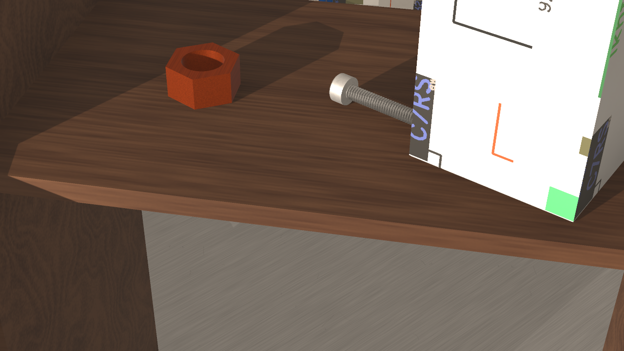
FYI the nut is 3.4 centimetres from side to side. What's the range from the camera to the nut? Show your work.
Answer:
True size = 3.4 cm, as given
Edges: (167, 79), (239, 72)
Size in the image = sqrt((239 - 167)**2 + (79 - 72)**2) = 72 px
Focal length ~ 960 px
Distance from the camera = focal length * true size / size in the image = 960 * 3.4 / 72 = 45.3 cm
